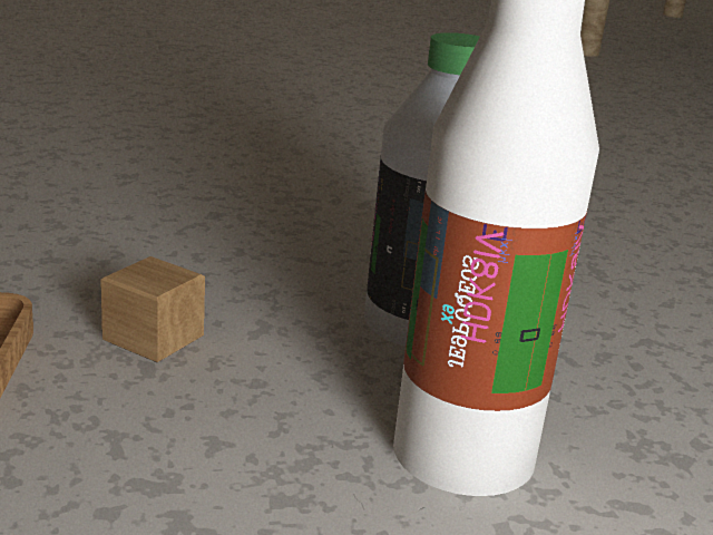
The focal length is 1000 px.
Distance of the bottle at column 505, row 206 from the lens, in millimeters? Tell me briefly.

It's 347 mm away.

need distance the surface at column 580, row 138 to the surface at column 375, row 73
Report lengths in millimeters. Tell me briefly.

It's about 699 mm.

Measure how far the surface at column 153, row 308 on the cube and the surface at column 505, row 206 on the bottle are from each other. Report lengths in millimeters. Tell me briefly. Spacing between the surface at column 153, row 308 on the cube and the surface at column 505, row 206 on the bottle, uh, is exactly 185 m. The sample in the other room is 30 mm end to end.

I think there's been a mix-up: it looks like 185 mm, not 185 m.

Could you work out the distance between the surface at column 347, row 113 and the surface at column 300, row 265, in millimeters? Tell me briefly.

Looks like 330 mm.

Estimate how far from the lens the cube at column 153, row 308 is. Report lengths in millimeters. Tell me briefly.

About 456 mm from the camera.

